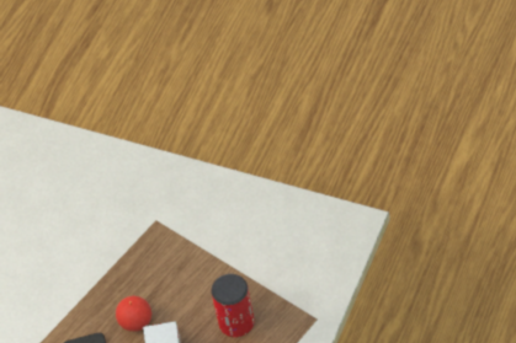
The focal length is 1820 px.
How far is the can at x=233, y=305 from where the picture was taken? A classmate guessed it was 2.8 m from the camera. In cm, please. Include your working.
Real span ≈ 6.3 cm
Opposite edges: (216, 308), (251, 301)
Span in the image = √((251 - 216)² + (308 - 301)²) = 36 px
Depth = focal length · real span / span in the image = 1820 · 6.3 / 36 = 318.5 cm
